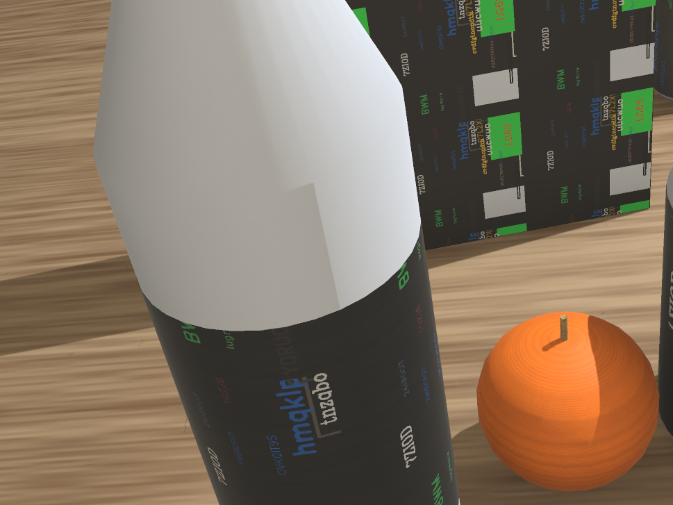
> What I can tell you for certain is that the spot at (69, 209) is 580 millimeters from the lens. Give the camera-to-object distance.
580 millimeters
